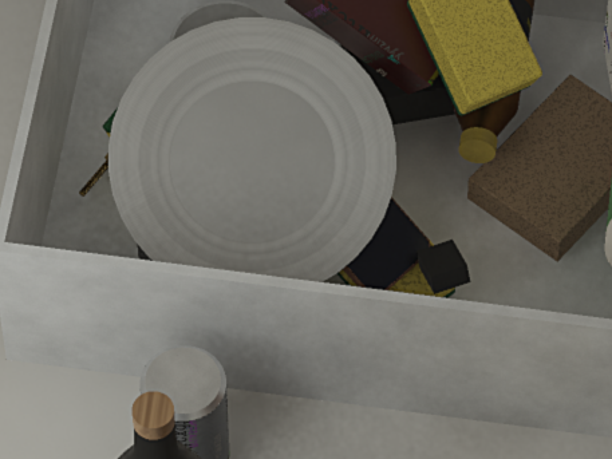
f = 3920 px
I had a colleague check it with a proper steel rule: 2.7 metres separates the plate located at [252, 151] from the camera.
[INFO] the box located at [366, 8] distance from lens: 2.73 metres
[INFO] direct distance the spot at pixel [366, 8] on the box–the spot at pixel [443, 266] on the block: 0.19 metres
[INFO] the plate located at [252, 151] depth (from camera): 2.7 metres
